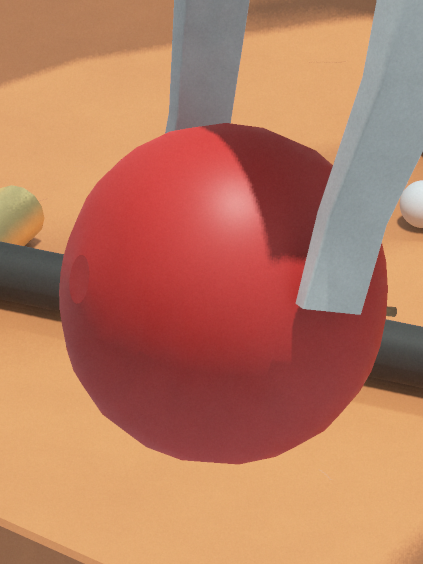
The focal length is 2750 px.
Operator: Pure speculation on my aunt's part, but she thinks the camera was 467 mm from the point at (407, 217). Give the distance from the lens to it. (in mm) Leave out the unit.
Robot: 1259
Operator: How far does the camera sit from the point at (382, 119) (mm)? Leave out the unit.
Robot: 605
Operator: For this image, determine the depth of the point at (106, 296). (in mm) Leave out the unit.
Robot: 640
